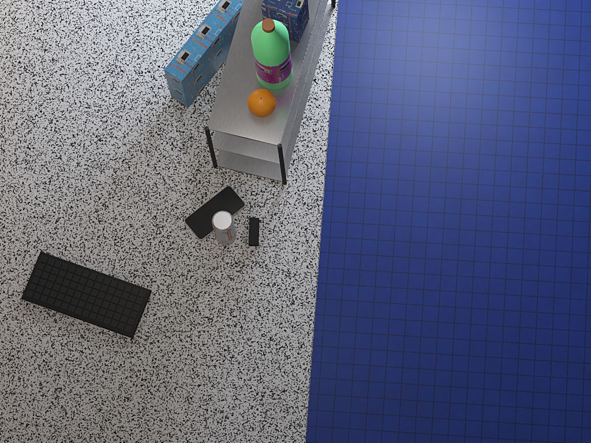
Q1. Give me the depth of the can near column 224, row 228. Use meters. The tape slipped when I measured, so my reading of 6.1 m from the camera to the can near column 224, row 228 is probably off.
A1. 5.34 m or so.

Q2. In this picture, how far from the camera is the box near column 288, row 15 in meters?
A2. Maybe 5.16 m.

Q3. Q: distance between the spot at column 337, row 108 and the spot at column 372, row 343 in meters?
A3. Around 0.71 m, point to point.

